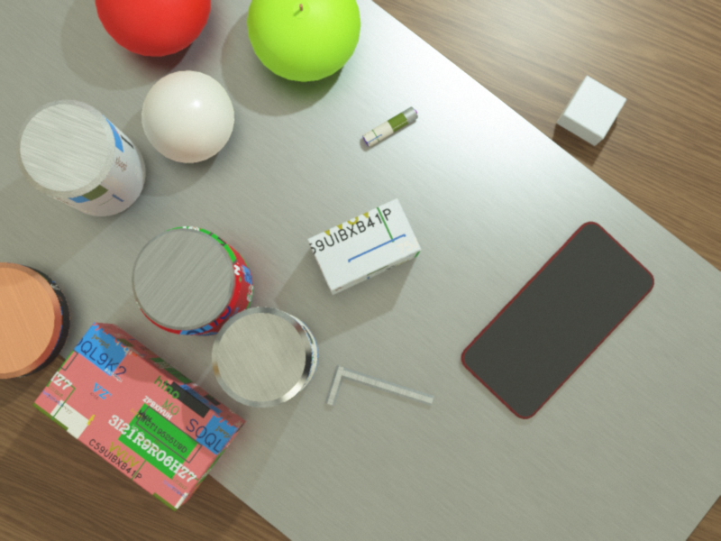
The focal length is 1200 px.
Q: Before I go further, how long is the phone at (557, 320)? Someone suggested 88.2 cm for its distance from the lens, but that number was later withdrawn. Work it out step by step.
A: Distance from the camera ≈ 90.1 cm
Opposite edges: (490, 391), (625, 248)
Apparent size = √((625 - 490)² + (391 - 248)²) = 197 px
True size = distance from the camera × apparent size / focal length = 90.1 × 197 / 1200 = 14.8 cm
